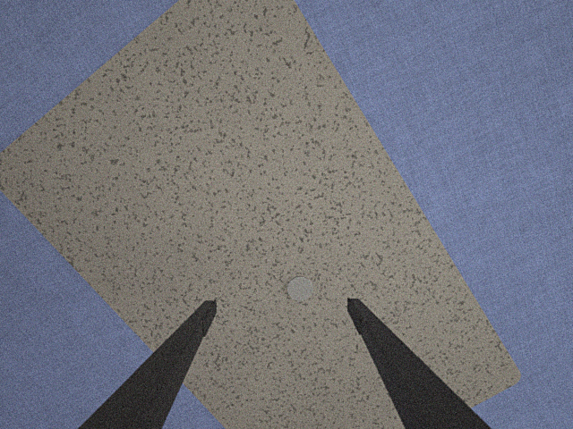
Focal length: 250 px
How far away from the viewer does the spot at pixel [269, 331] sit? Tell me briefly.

About 23.1 cm from the camera.

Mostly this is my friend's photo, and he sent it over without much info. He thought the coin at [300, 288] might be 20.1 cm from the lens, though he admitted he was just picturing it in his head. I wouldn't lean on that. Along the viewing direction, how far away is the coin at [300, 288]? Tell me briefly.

Looks like 22.1 cm.

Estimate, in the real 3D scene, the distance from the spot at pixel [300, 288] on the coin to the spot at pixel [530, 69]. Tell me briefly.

Close to 24.5 cm.

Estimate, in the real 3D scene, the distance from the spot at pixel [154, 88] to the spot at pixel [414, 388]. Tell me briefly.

It's about 23.1 cm.

